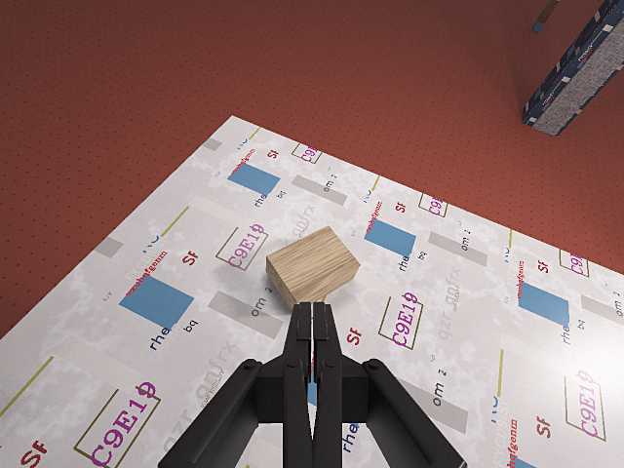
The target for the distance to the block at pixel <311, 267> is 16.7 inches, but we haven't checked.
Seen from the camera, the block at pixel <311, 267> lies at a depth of 10.5 inches.
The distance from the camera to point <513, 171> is 56.2 inches.
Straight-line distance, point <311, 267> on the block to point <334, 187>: 4.9 inches.
